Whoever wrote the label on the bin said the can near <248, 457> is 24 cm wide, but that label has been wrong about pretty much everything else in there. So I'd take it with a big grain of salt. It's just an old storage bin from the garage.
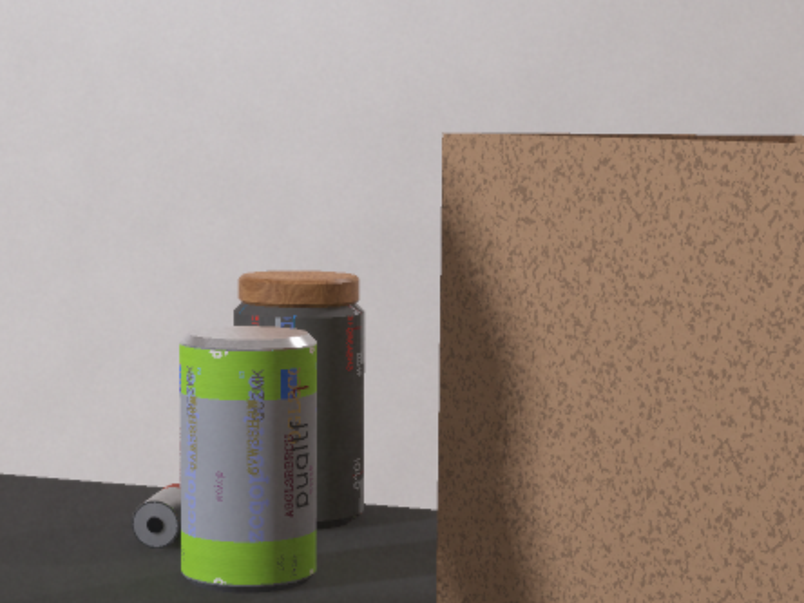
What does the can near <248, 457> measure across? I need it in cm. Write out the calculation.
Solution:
Distance ≈ 94.1 cm
Edges: (181, 459), (315, 459)
Apparent span = 315 - 181 = 134 px
Focal length ≈ 1970 px
Real span = distance * apparent span / focal length = 94.1 * 134 / 1970 = 6.4 cm
